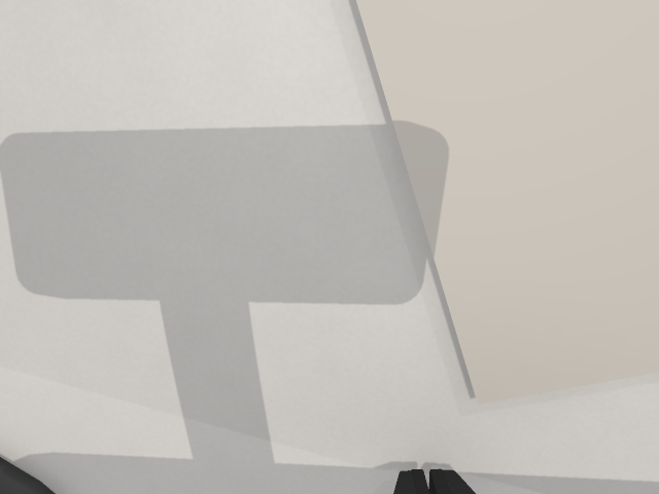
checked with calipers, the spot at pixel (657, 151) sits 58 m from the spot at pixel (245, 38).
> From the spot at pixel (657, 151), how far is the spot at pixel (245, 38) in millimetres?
58 m can't be right. It looks like about 58 millimetres.
